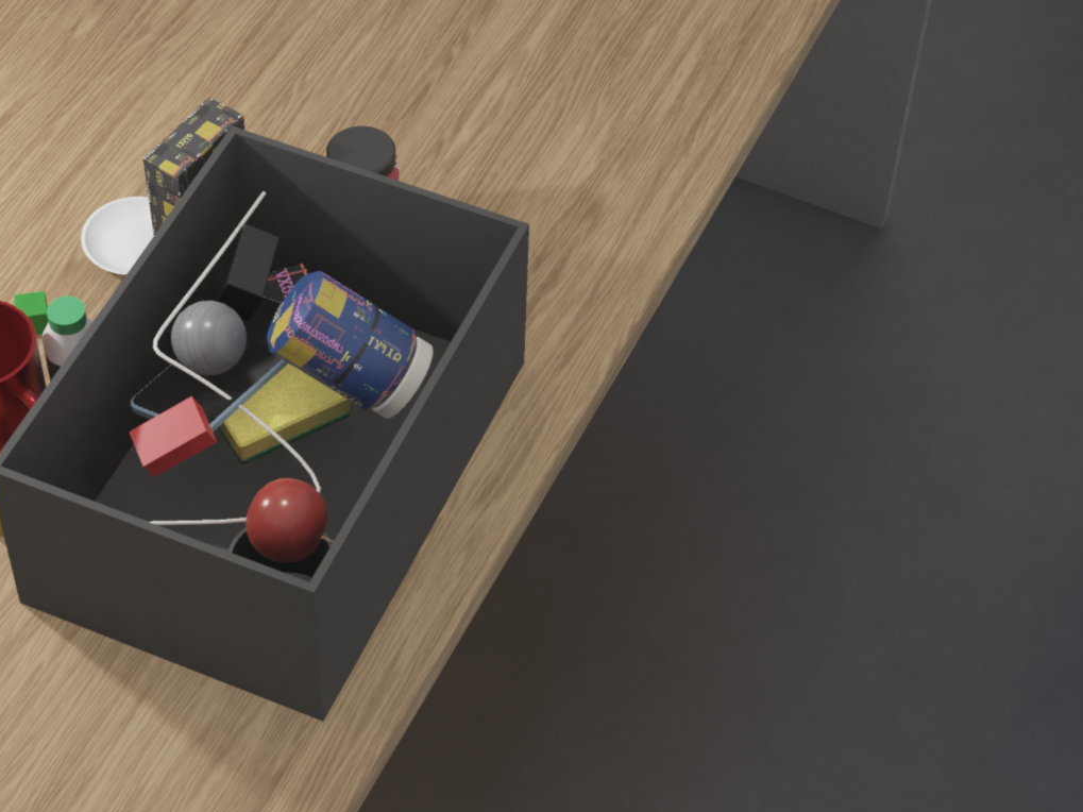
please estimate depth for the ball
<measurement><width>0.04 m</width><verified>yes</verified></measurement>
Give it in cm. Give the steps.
Real span = 4.0 cm (given)
Edges: (171, 337), (246, 337)
Span in the image = 246 − 171 = 75 px
Focal length ≈ 2500 px
Depth = focal length × real span ÷ span in the image = 2500 × 4.0 ÷ 75 = 133.3 cm
